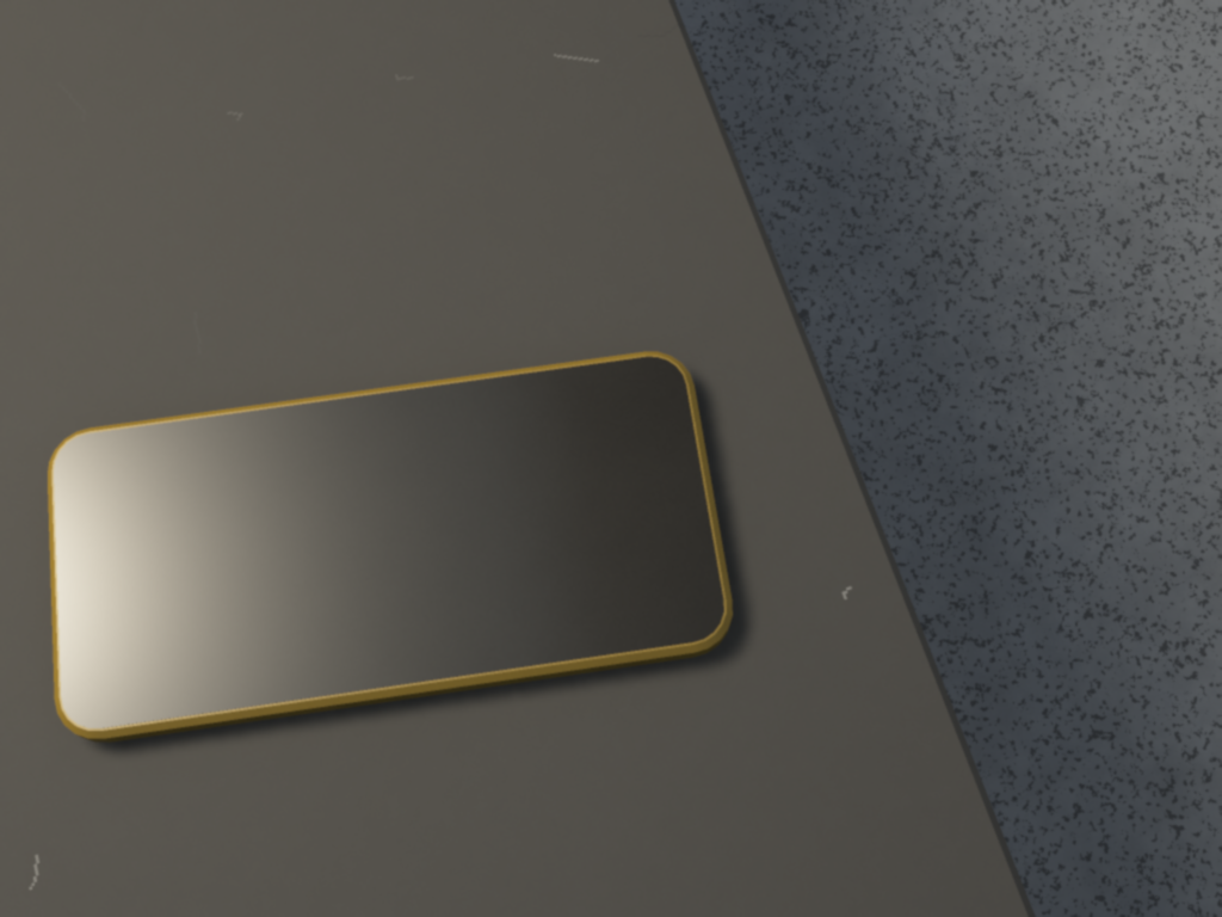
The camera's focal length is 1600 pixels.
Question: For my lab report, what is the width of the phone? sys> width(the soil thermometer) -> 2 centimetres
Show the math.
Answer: Distance from the camera ≈ 36.5 cm
Edges: (356, 392), (400, 699)
Span in pixels = √((400 − 356)² + (699 − 392)²) = 310 px
Actual span = distance from the camera × span in pixels / focal length = 36.5 × 310 / 1600 = 7.1 cm
